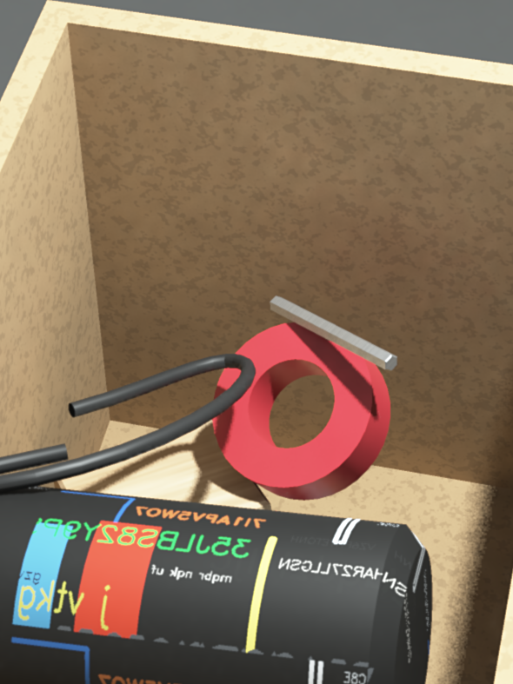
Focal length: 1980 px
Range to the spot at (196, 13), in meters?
2.36

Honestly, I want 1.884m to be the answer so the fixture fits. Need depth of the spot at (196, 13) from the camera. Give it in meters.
2.36

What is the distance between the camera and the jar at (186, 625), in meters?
0.533

